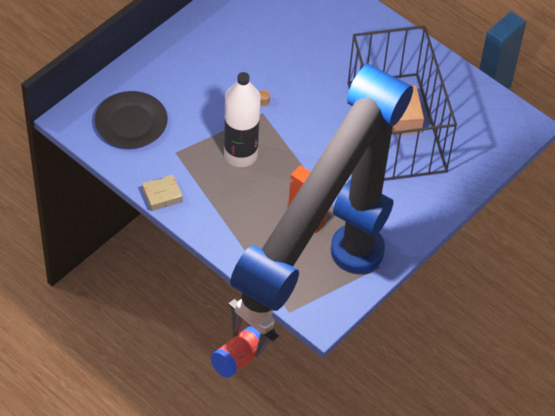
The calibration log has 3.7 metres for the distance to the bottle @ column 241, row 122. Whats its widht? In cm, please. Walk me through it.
Distance ≈ 370.0 cm (as stated)
Edges: (225, 119), (259, 120)
Size in the image = √((259 - 225)² + (120 - 119)²) = 34 px
Focal length ≈ 1680 px
True size = distance × size in the image / focal length = 370.0 × 34 / 1680 = 7.5 cm
